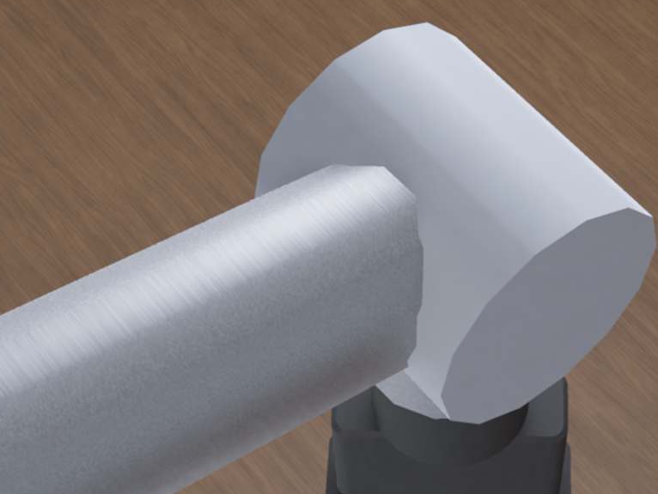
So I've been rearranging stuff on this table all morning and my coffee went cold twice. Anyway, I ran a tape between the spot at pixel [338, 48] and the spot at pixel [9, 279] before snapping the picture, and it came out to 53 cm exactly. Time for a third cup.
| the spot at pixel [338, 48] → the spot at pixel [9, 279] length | 53 cm |
